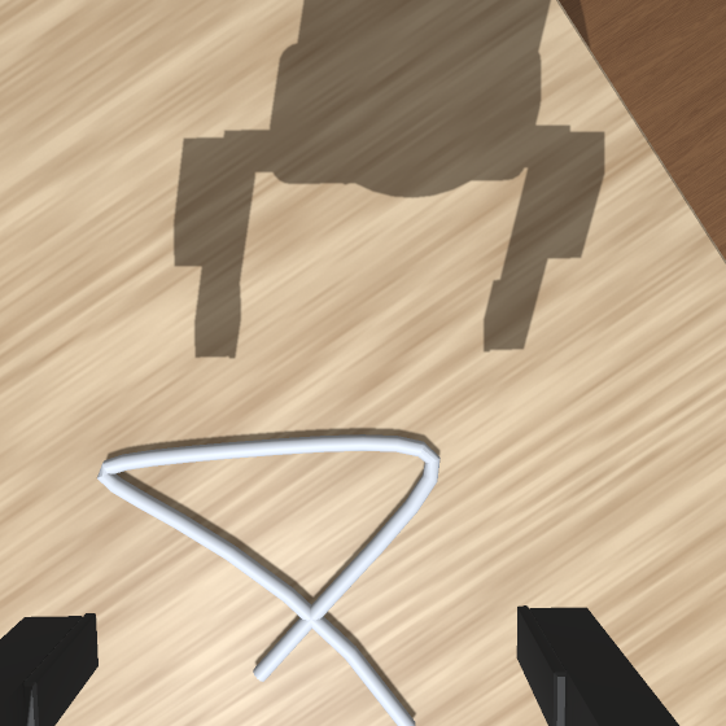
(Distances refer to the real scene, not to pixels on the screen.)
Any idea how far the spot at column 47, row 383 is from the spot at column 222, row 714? approx. 14 centimeters
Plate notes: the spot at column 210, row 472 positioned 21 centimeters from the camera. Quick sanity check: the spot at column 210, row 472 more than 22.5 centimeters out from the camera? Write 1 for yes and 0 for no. 0
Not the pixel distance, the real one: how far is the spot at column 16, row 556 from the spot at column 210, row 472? approx. 7.1 centimeters
